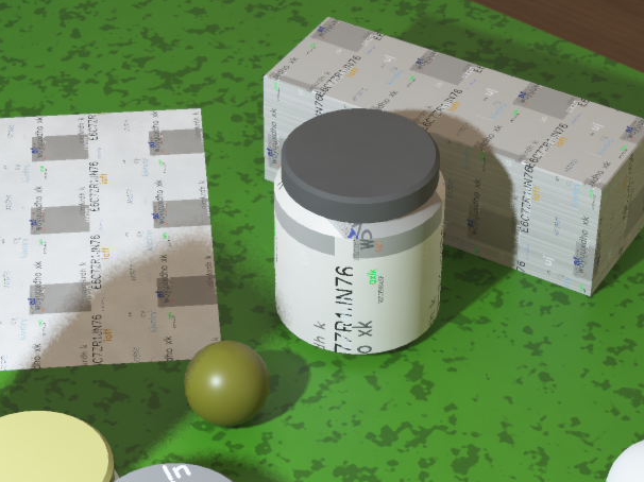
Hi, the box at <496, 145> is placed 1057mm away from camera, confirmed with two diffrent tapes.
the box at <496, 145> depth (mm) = 1057
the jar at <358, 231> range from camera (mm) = 986
